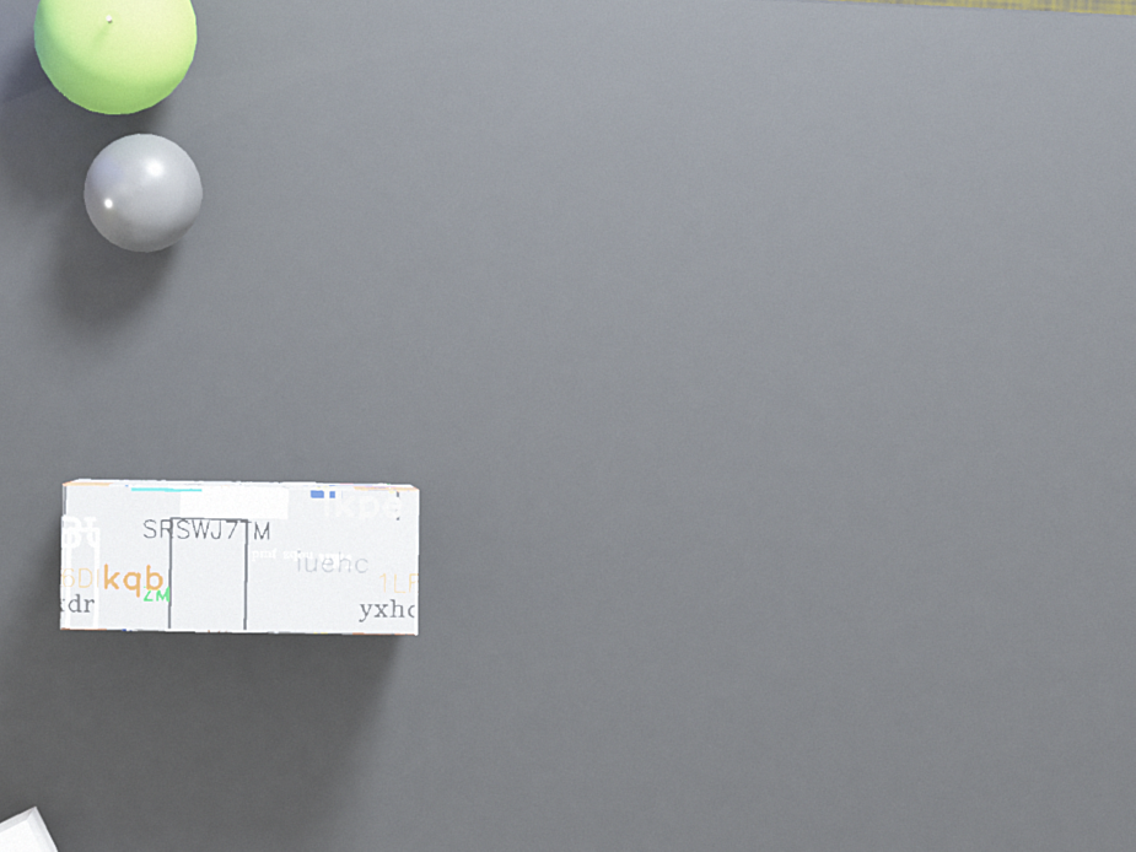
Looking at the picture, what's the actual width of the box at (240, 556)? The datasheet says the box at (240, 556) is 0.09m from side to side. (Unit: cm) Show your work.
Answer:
Physical size = 9.0 cm (from the question)
There's nothing to calculate: the width is 9.0 cm.
